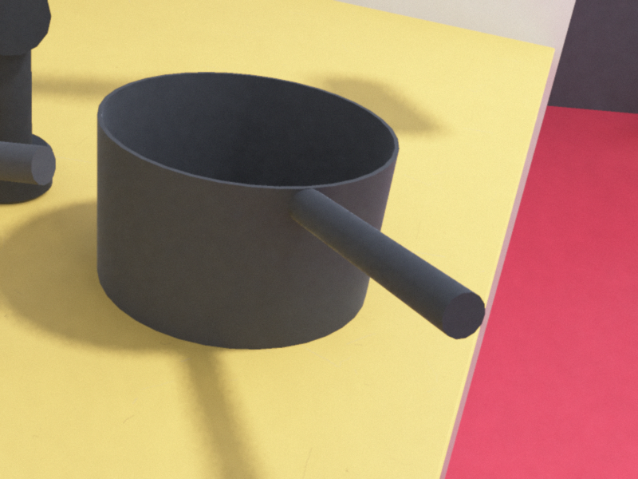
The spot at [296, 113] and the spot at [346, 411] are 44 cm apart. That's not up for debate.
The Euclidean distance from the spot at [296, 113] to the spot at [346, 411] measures 44 cm.
